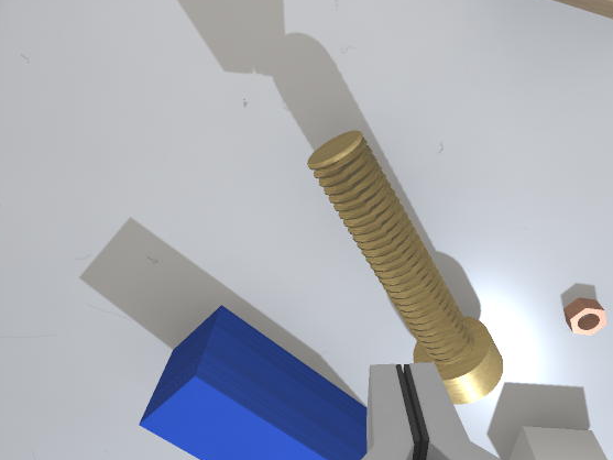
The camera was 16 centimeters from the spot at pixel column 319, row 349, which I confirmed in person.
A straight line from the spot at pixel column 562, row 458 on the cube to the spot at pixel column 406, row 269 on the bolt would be 10.3 centimeters long.
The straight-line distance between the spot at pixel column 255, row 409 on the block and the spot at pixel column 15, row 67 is 11.1 centimeters.
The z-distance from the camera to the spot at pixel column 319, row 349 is 16 centimeters.
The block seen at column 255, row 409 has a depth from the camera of 13.4 centimeters.
